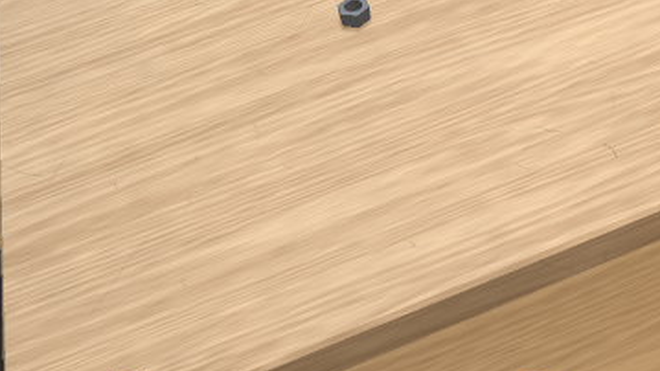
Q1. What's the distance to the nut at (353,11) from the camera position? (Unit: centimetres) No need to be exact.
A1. Approximately 36 cm

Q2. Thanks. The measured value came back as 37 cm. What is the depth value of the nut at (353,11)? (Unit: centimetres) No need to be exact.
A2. 37 cm

